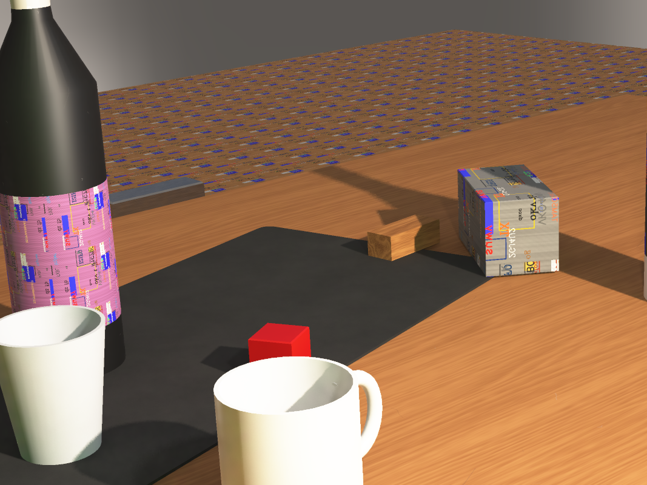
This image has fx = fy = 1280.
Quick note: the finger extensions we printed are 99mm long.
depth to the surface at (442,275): 1234mm
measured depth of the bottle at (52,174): 980mm
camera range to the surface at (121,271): 1309mm
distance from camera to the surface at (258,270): 1279mm
